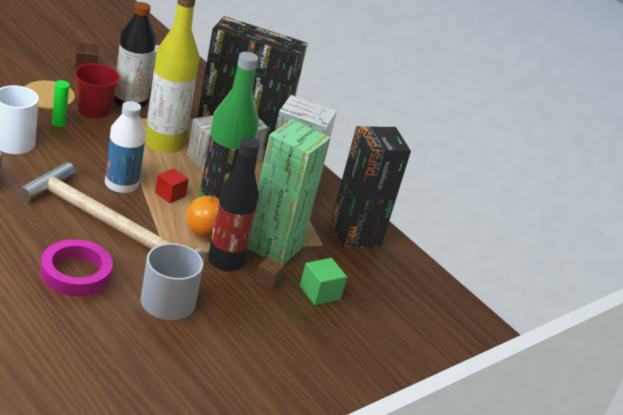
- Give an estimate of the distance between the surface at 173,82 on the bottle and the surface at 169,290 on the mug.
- 1.5 feet
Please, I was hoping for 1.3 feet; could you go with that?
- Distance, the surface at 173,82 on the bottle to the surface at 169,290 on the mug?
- 1.5 feet
